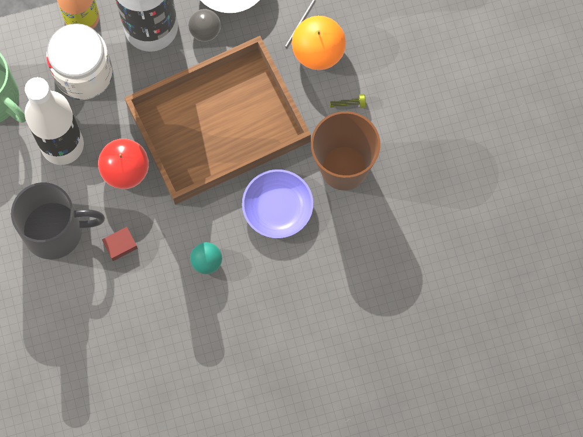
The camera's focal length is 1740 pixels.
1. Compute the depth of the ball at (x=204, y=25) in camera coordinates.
~240 cm
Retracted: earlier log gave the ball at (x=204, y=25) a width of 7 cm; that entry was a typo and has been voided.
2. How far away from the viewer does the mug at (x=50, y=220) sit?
~236 cm
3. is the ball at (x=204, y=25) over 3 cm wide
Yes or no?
yes
